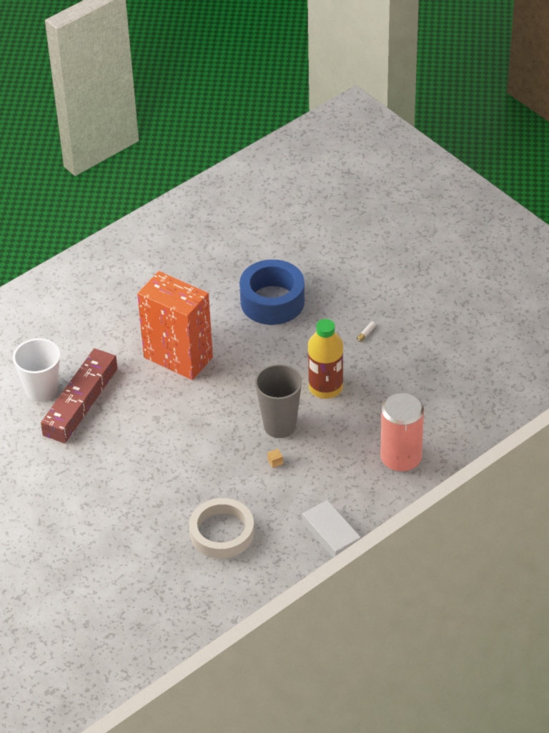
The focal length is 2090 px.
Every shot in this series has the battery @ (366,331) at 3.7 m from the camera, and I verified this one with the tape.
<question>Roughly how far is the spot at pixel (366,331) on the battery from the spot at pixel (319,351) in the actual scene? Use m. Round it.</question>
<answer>0.2</answer>
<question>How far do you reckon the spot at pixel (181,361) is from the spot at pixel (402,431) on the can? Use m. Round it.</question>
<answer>0.4</answer>
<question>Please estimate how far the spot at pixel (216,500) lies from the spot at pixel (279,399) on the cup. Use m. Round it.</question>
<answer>0.2</answer>
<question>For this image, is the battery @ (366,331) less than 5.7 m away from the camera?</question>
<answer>Yes.</answer>
